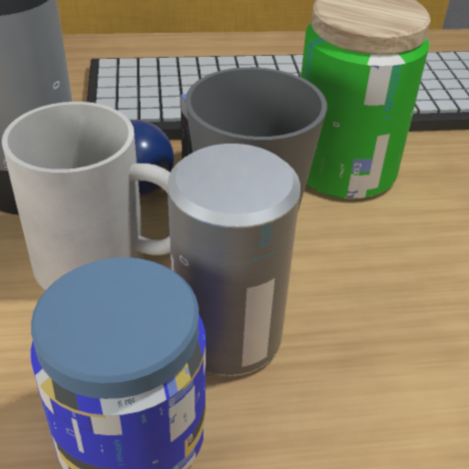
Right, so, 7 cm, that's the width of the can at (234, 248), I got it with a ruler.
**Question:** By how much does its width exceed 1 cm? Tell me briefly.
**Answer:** That comes to 6 cm.

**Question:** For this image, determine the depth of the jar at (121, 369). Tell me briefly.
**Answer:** It's 30 cm away.

